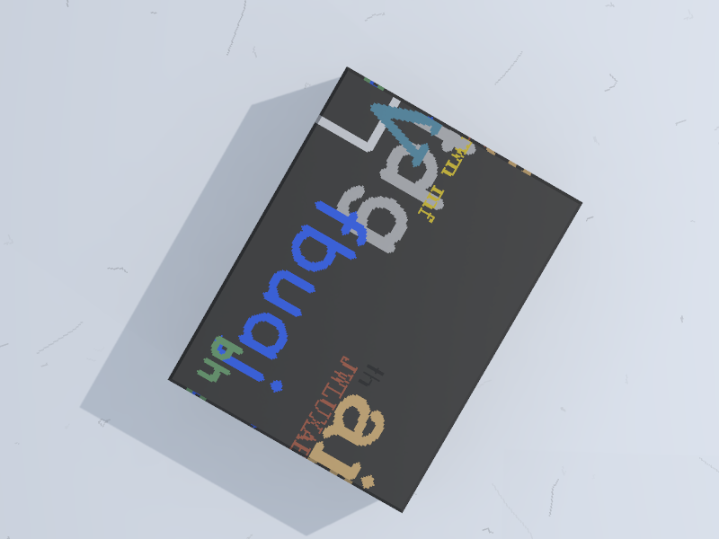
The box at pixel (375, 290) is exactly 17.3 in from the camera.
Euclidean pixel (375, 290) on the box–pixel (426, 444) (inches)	1.7
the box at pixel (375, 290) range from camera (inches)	17.3
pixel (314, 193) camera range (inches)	17.2
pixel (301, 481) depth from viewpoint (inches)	18.8
